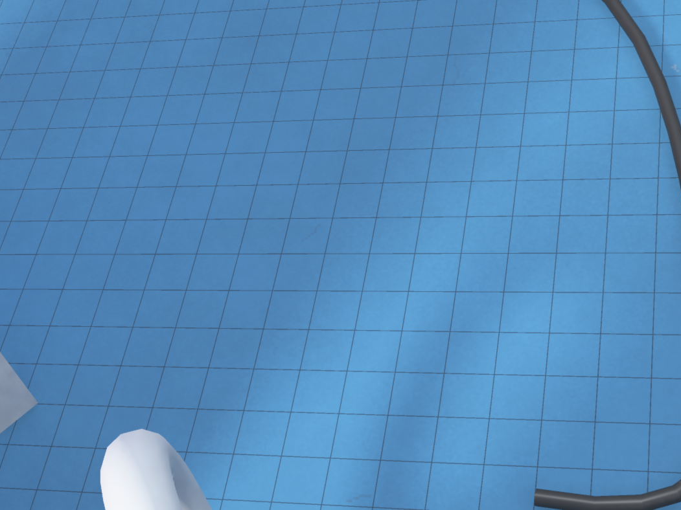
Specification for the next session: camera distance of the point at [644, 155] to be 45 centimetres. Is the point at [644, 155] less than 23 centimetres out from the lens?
No.
